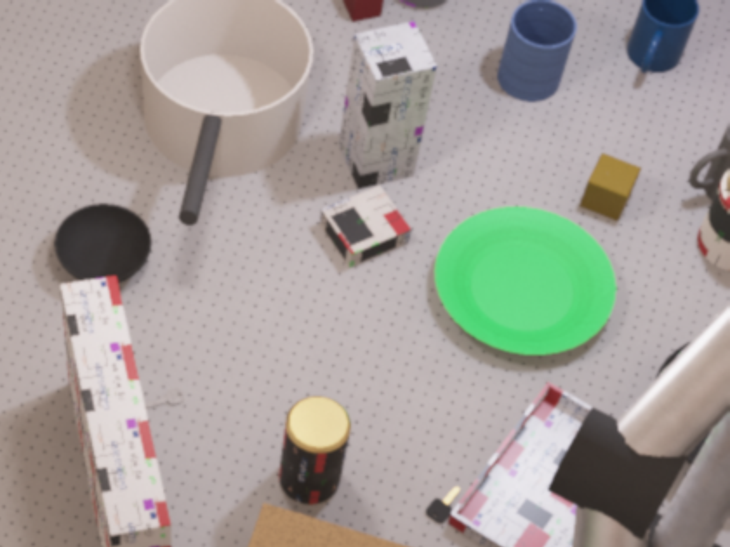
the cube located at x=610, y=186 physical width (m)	0.05
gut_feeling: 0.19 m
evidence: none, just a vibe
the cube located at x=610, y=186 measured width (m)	0.05
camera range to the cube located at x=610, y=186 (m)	1.93
